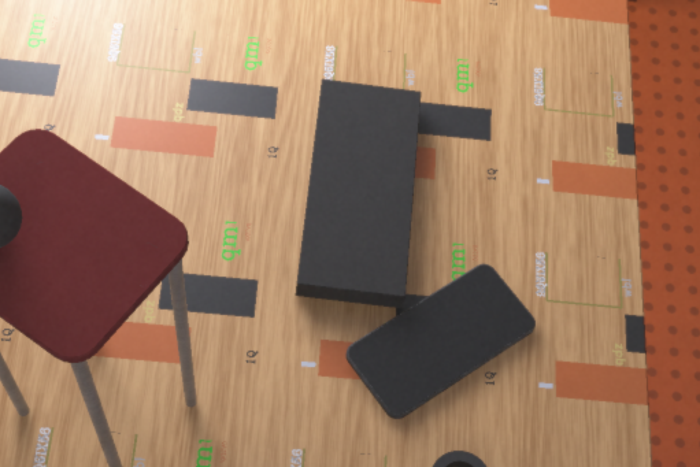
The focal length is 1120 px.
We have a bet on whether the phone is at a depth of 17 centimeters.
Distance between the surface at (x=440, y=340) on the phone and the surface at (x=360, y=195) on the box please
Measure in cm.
About 15 centimeters
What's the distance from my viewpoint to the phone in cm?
About 94 centimeters
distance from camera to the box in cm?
About 98 centimeters
